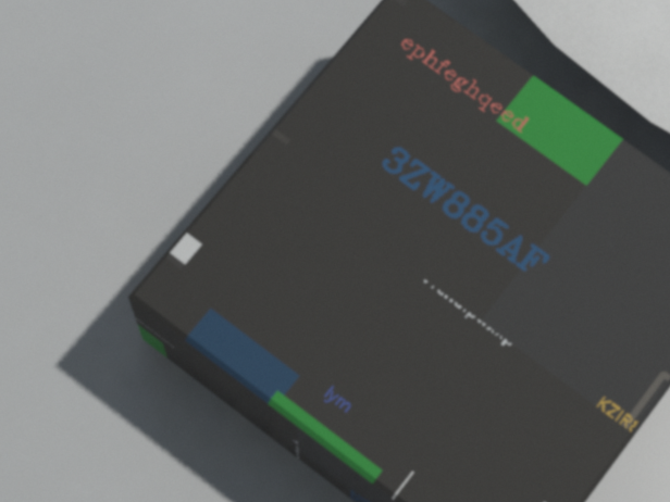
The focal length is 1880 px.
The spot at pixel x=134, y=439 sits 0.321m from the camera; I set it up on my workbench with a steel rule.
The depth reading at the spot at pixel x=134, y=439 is 0.321m.
